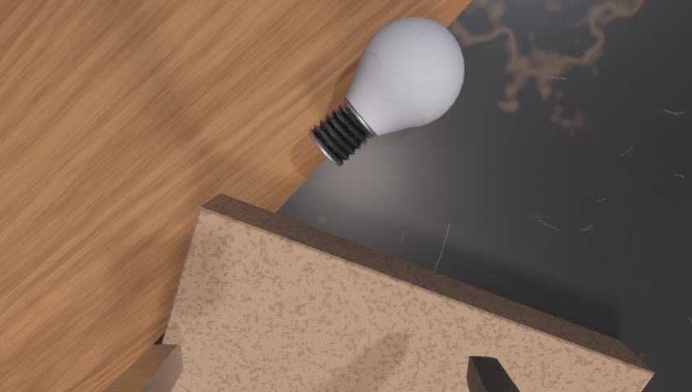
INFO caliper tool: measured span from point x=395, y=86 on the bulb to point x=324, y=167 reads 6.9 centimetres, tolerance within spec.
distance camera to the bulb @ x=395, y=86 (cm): 14.6
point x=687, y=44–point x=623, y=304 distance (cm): 14.1
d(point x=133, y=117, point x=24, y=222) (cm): 9.6
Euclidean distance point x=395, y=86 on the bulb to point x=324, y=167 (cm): 6.9
